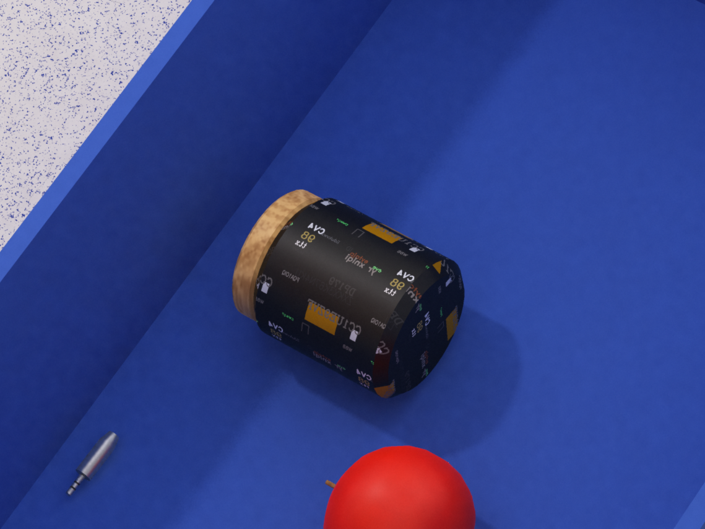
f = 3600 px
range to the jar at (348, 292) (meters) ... 1.92
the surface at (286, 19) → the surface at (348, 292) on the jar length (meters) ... 0.17
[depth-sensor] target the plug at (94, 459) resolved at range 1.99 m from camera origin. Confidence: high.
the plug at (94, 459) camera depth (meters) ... 1.99
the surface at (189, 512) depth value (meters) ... 1.97
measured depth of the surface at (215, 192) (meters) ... 2.03
